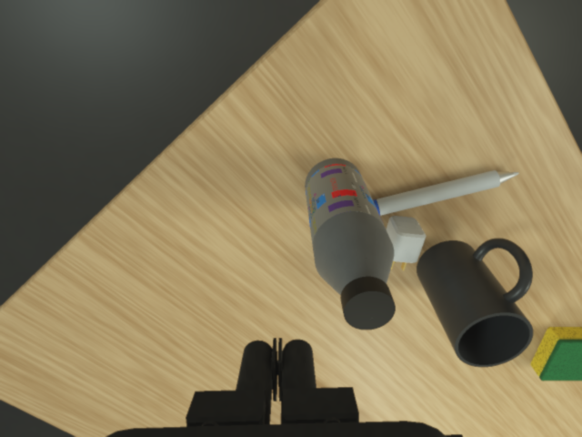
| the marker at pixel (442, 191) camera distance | 14.1 inches |
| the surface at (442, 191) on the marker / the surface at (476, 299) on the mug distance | 4 inches |
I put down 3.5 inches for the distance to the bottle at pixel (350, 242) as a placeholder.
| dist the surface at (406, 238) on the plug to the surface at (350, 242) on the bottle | 5.2 inches |
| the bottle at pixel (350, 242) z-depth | 9.6 inches |
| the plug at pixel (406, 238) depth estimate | 14.1 inches |
